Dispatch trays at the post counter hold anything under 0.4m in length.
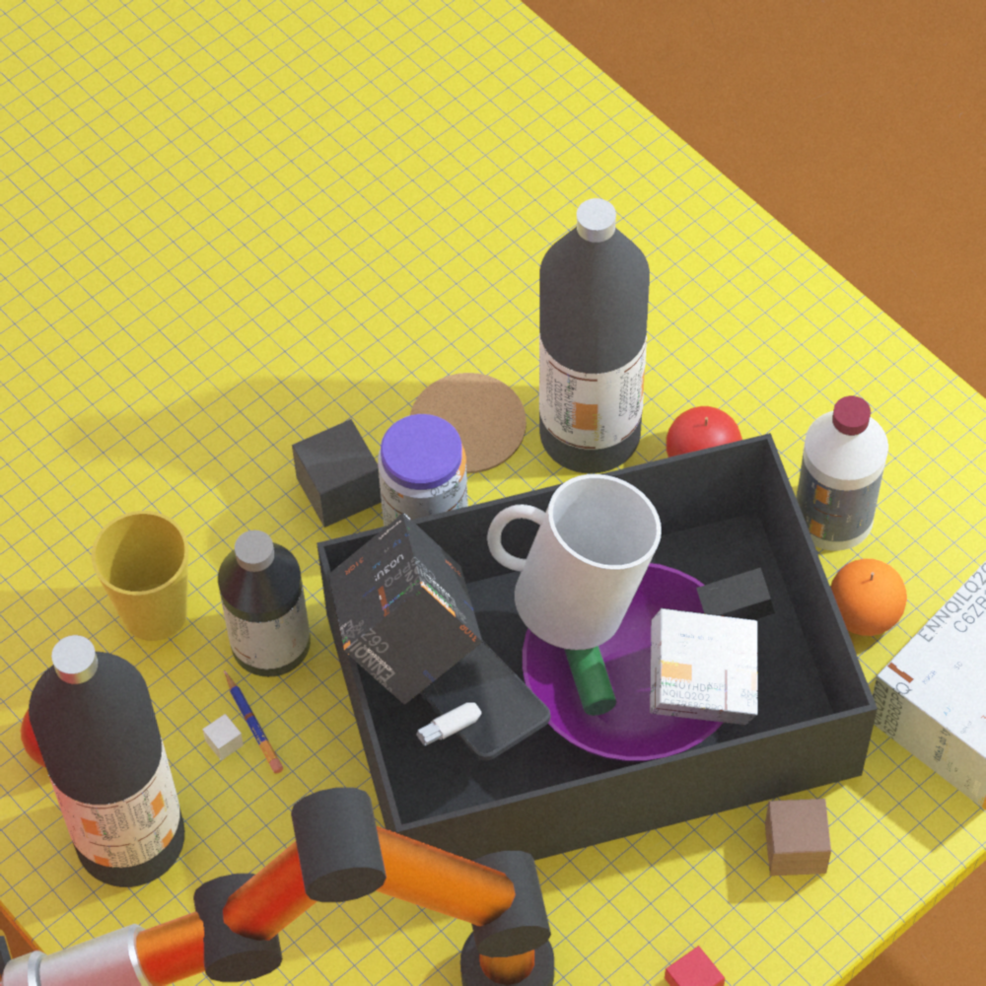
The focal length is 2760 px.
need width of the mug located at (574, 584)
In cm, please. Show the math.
Depth ≈ 217.4 cm
Opposite edges: (515, 593), (660, 528)
Size in the image = sqrt((660 - 515)^2 + (593 - 528)^2) = 159 px
Actual size = depth * size in the image / focal length = 217.4 * 159 / 2760 = 12.5 cm
